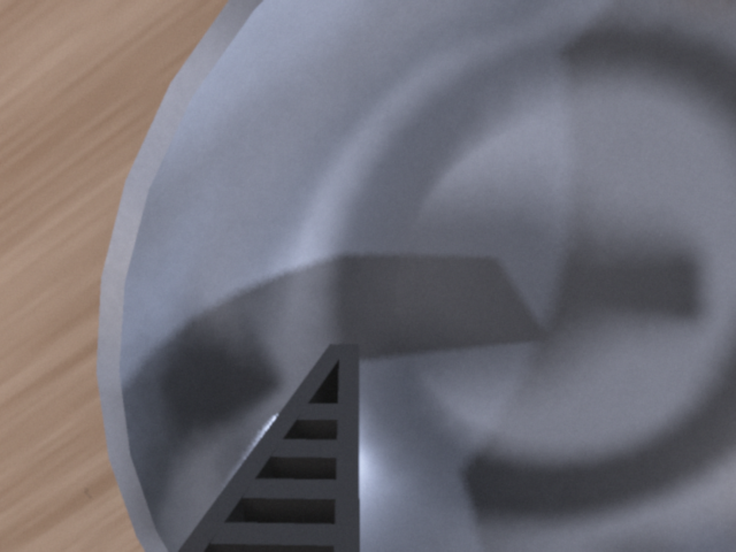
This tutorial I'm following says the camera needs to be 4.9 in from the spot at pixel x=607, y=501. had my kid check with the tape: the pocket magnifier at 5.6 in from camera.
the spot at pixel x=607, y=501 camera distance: 6.8 in
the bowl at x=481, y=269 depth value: 6.2 in
